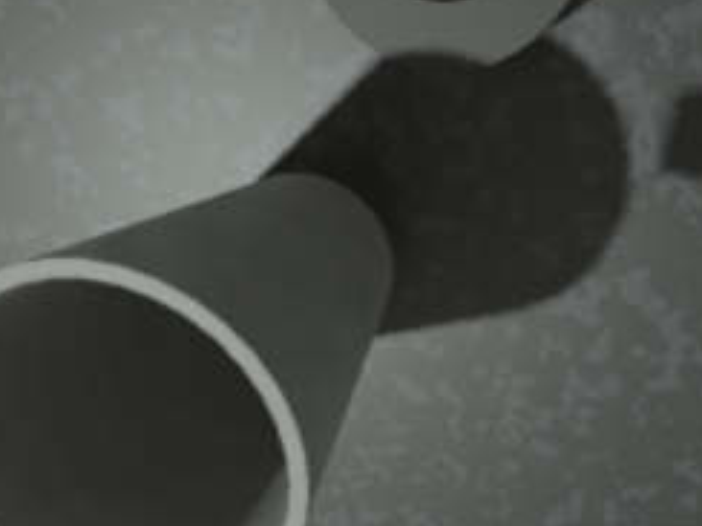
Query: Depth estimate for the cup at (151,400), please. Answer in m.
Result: 0.207 m
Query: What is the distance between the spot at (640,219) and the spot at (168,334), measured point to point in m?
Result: 0.116 m
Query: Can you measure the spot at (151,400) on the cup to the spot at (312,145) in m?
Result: 0.074 m
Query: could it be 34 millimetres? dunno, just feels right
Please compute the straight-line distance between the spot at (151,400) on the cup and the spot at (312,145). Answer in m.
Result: 0.074 m
